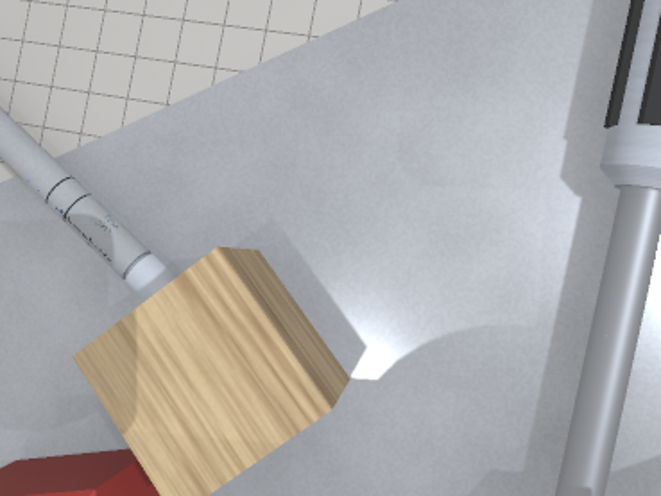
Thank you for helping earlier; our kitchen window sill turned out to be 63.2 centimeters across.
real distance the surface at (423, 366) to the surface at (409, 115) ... 5.1 centimeters
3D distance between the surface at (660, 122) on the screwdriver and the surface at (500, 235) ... 3.4 centimeters
